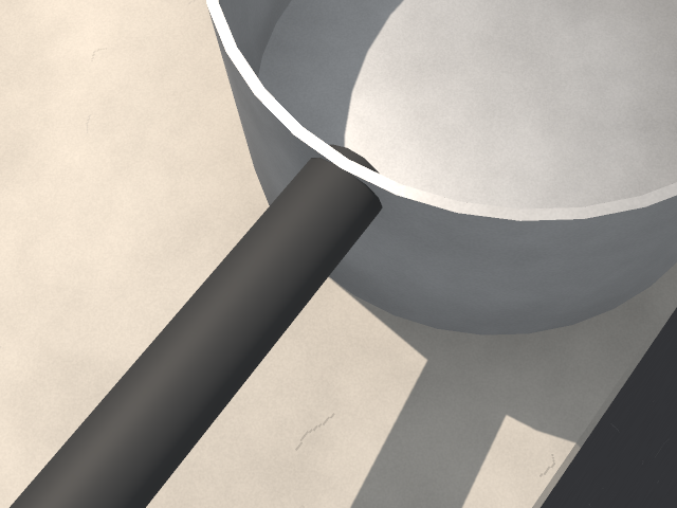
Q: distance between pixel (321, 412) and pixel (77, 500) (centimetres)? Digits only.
12.9
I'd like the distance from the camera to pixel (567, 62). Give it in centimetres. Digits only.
37.4
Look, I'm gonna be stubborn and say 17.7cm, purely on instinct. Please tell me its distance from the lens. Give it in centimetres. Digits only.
37.4
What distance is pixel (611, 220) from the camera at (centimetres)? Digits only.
25.8
